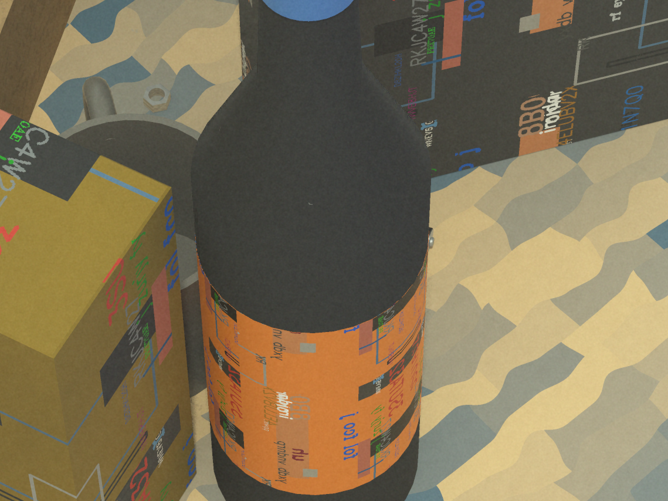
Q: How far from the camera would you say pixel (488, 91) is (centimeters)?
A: 110.6 centimeters.
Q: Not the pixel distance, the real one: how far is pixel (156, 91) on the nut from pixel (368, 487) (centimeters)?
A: 21.5 centimeters.
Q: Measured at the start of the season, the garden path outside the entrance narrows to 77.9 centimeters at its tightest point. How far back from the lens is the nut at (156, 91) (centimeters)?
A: 116.4 centimeters.
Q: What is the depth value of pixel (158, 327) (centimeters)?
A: 96.1 centimeters.
